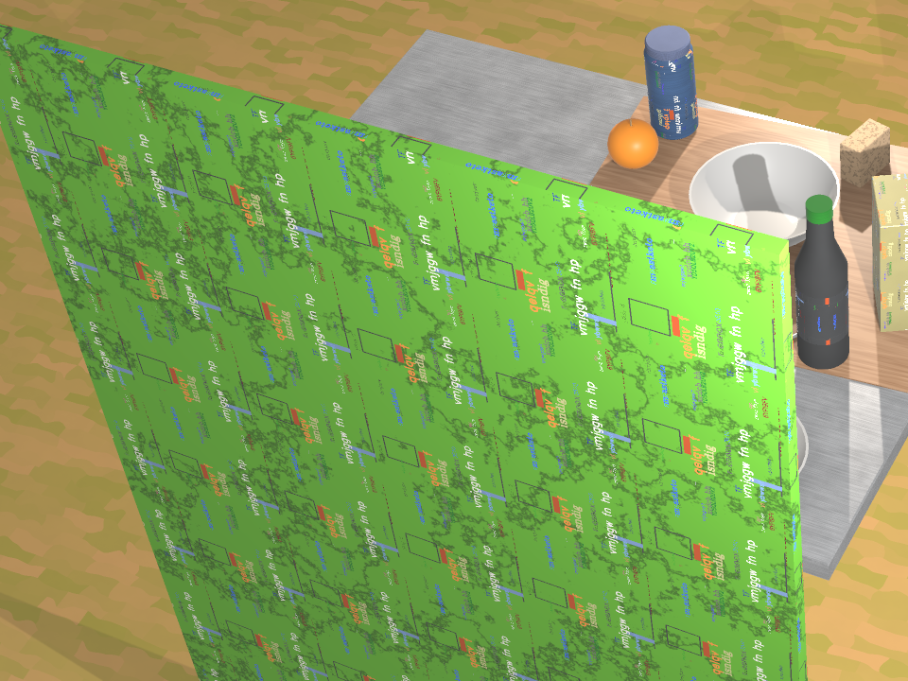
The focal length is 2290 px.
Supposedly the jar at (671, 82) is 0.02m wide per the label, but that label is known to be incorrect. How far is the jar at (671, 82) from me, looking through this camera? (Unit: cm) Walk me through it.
Actual size ≈ 6.0 cm
Endpoints: (647, 84), (694, 80)
Apparent size = √((694 − 647)² + (84 − 80)²) = 47 px
Distance from the camera = focal length × actual size ÷ apparent size = 2290 × 6.0 ÷ 47 = 292.3 cm
